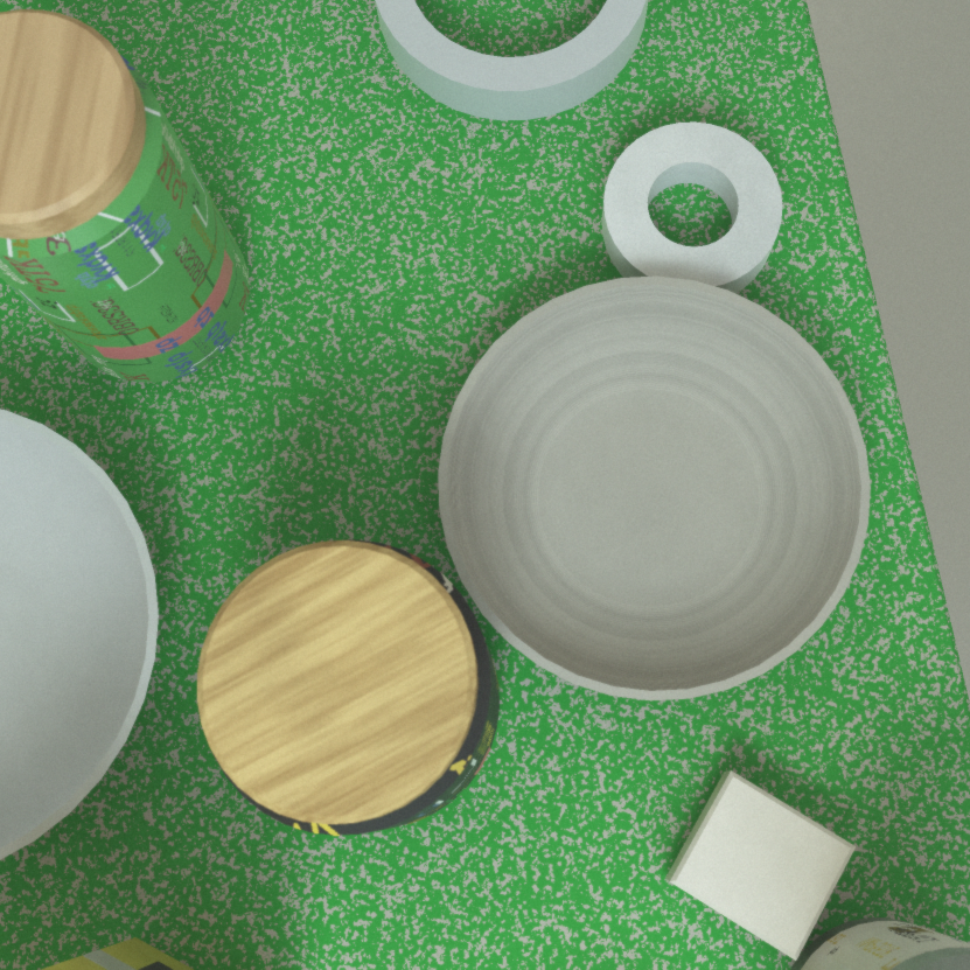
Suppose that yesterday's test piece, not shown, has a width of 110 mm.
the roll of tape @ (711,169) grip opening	63 mm
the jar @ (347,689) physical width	79 mm
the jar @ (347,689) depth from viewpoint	394 mm
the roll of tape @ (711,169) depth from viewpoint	533 mm
